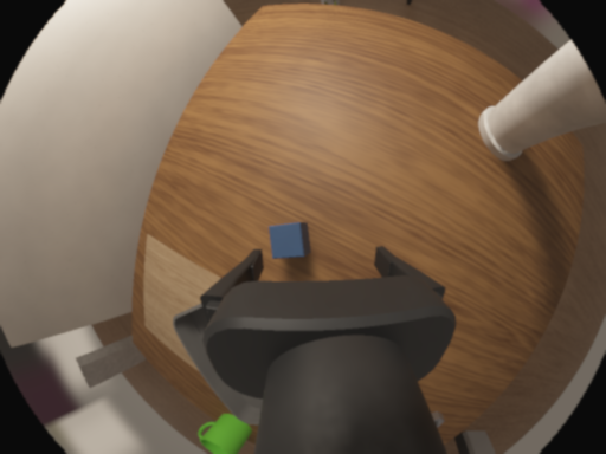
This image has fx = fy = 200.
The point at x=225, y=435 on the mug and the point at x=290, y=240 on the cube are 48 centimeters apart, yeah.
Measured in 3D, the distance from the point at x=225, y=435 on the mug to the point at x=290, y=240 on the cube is 48 centimeters.
